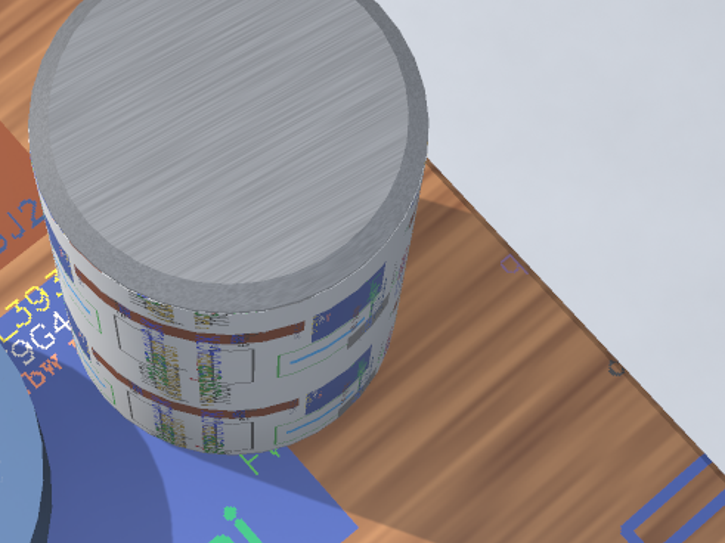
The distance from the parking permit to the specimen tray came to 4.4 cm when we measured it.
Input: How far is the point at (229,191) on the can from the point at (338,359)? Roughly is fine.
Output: around 6 cm
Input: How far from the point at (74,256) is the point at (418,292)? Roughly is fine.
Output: around 12 cm
